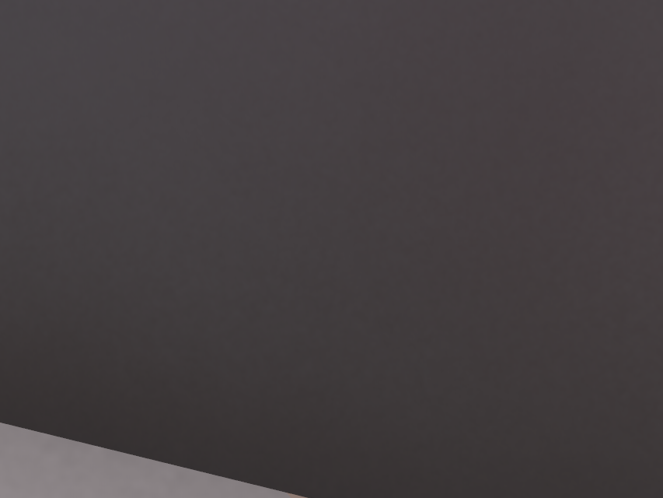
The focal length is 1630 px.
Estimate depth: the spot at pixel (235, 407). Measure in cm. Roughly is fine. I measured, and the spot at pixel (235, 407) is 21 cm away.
21 cm.
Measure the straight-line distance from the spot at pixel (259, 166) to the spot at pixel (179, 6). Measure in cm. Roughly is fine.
2 cm.
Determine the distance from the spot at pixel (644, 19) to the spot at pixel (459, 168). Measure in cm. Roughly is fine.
3 cm.
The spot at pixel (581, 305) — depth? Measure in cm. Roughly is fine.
18 cm.
